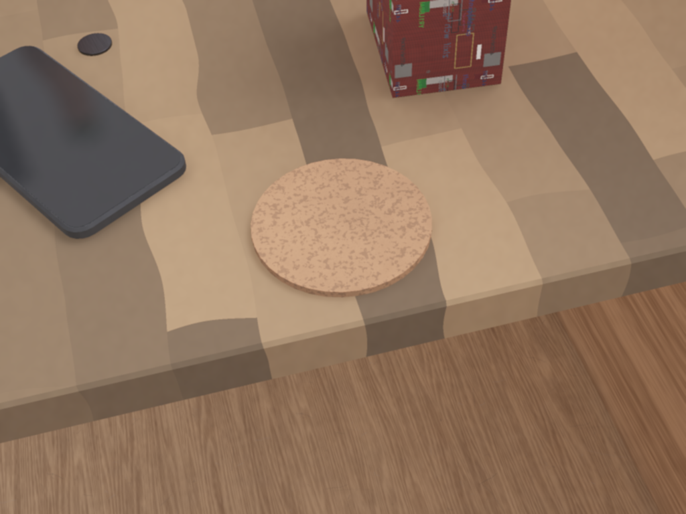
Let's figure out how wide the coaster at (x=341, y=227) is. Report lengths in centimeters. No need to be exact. 9
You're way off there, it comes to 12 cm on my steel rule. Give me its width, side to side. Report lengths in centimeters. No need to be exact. 12
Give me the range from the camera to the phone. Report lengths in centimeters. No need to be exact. 67
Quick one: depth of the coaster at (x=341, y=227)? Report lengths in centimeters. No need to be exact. 61
